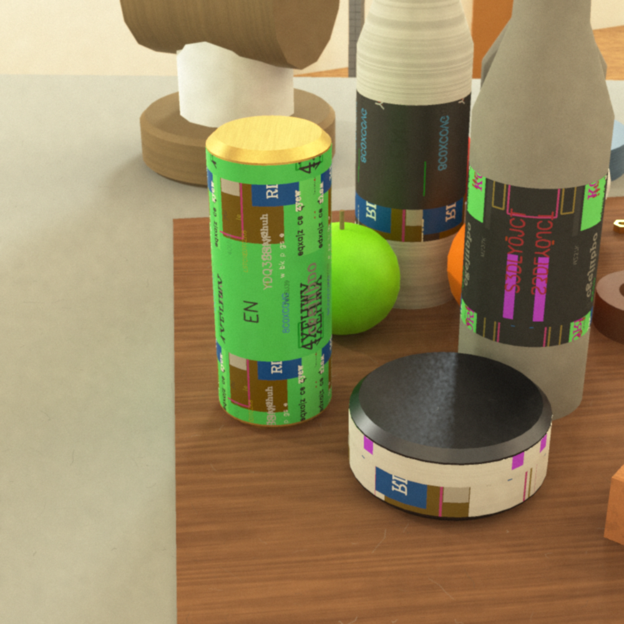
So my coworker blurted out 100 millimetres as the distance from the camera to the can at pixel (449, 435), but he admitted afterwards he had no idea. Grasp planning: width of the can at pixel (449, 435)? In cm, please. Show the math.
Distance ≈ 48.0 cm
Edges: (349, 431), (549, 441)
Apparent size = √((549 − 349)² + (441 − 431)²) = 200 px
Focal length ≈ 1170 px
Actual size = distance × apparent size ÷ focal length = 48.0 × 200 ÷ 1170 = 8.2 cm
